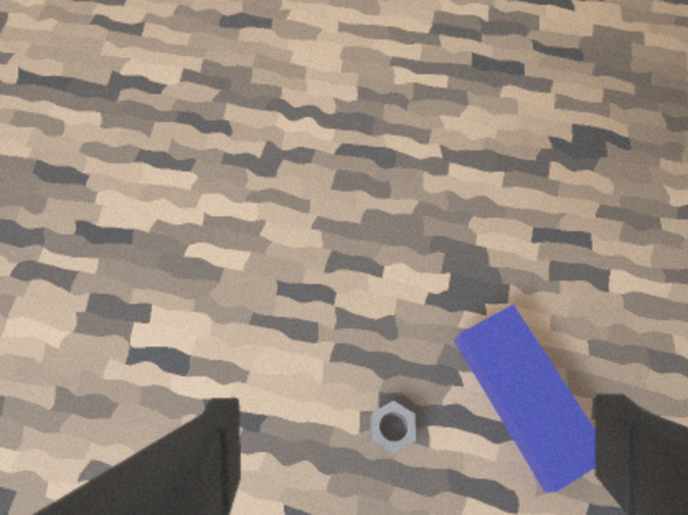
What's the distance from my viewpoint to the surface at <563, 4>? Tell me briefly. Its depth is about 40 centimetres.
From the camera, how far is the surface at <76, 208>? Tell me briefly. 34 centimetres, roughly.
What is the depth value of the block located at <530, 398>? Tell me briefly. It's about 30 centimetres away.
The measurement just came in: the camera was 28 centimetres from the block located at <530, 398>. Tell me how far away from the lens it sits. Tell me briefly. 28 centimetres from the camera.
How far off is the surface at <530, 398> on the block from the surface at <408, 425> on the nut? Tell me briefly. 5 centimetres
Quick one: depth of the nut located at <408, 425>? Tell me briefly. 28 centimetres from the camera.
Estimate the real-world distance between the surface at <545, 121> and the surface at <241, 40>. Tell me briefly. I get 17 centimetres.
